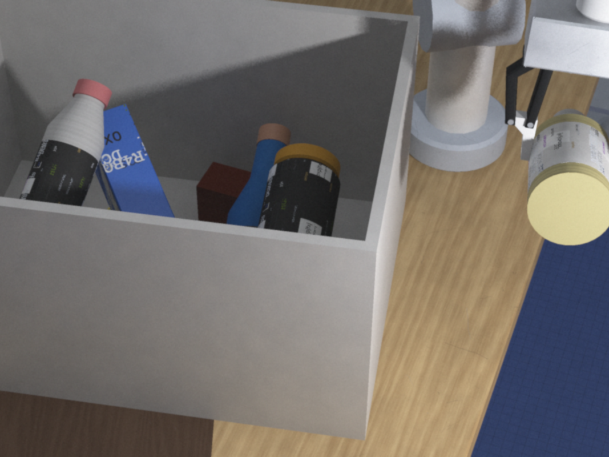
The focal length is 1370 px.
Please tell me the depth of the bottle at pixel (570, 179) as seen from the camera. Approx. 39 inches
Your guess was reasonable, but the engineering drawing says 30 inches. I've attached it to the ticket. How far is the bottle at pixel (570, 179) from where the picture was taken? 30 inches
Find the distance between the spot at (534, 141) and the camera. Approx. 32.1 inches
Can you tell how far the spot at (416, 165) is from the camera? Approx. 42.2 inches
